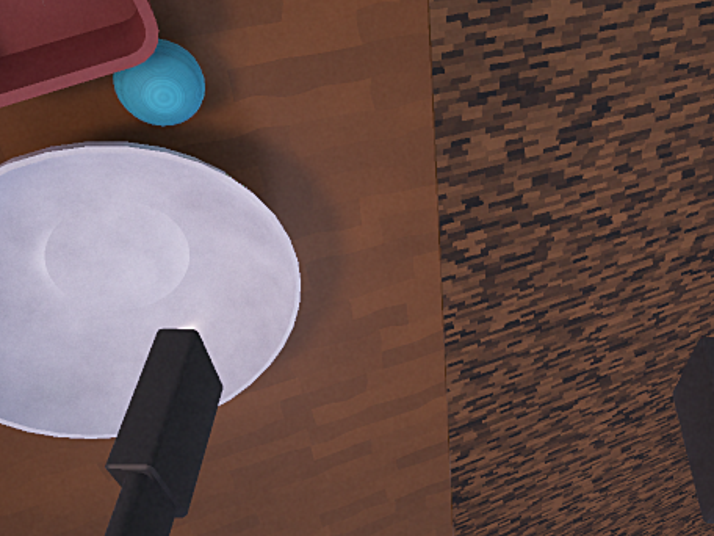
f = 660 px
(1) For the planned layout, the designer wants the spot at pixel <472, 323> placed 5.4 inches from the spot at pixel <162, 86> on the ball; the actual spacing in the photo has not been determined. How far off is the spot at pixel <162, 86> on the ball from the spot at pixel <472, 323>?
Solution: 54.4 inches.
